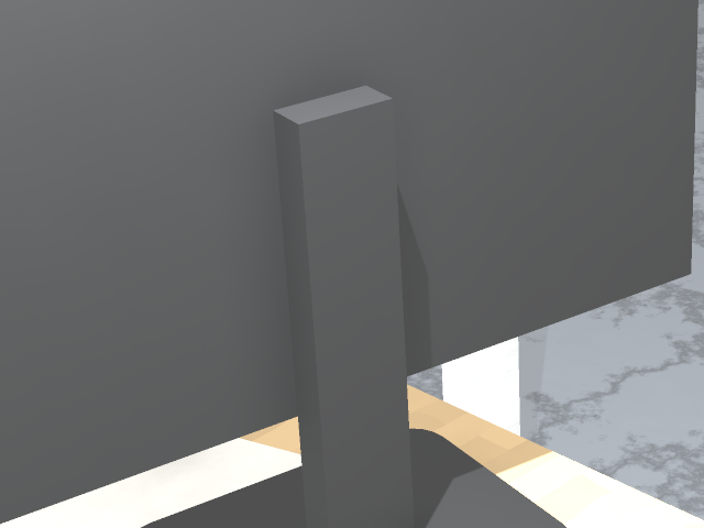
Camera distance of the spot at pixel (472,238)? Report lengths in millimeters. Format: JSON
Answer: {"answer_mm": 1006}
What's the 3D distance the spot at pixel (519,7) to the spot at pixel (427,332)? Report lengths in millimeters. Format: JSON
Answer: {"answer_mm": 187}
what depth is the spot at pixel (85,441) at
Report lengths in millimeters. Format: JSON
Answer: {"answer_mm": 914}
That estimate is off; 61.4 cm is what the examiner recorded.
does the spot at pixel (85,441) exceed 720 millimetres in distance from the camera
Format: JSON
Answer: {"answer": false}
